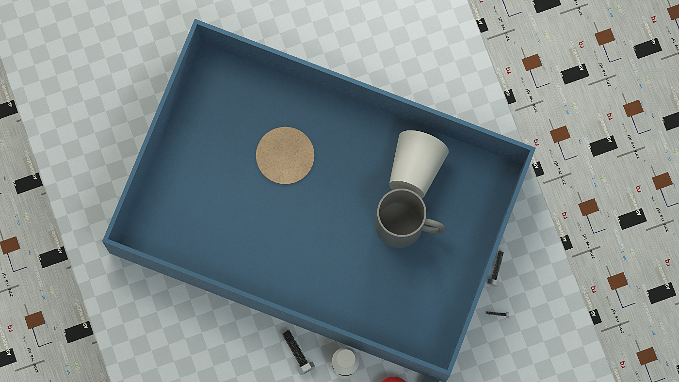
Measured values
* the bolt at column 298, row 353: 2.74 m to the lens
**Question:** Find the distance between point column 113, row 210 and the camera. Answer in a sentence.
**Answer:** It's 2.79 m away.

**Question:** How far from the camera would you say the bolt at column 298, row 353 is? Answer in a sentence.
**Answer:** The camera is 2.74 m from the bolt at column 298, row 353.

